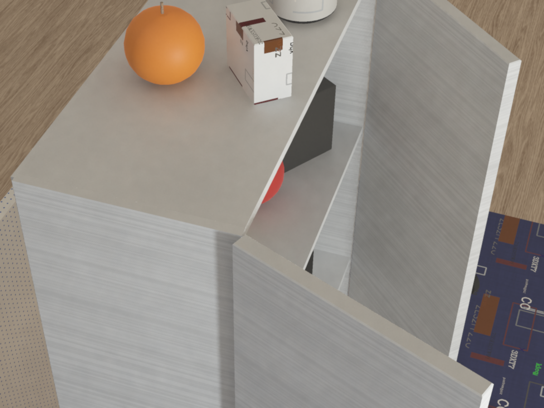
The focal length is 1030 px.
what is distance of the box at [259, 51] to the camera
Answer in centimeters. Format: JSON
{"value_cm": 82.3}
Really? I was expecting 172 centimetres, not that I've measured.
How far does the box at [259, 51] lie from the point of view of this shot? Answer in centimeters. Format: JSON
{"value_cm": 82.3}
